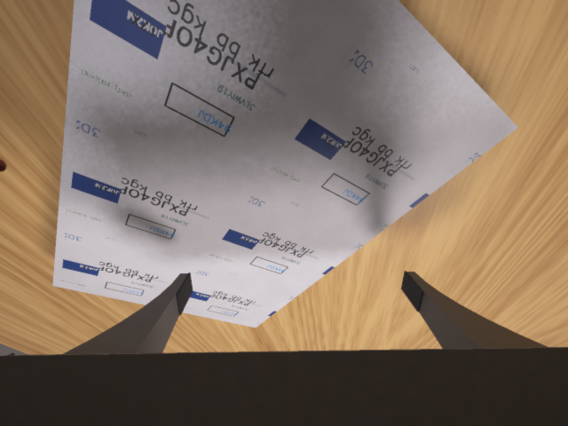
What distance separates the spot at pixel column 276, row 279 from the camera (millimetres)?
Approximately 167mm.

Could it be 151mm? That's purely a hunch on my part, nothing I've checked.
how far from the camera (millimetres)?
167mm, roughly.

